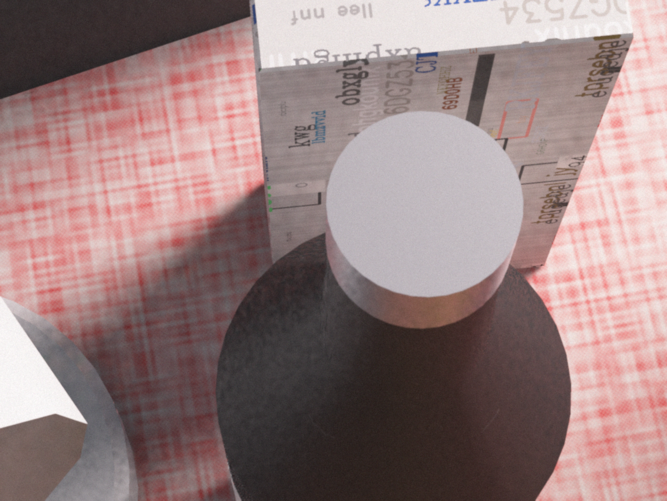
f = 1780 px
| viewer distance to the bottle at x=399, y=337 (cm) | 28.9 |
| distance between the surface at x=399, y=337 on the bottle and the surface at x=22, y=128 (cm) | 33.4 |
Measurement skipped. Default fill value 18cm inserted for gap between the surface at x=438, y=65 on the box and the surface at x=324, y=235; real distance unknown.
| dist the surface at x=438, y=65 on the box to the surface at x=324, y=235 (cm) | 6.1 |
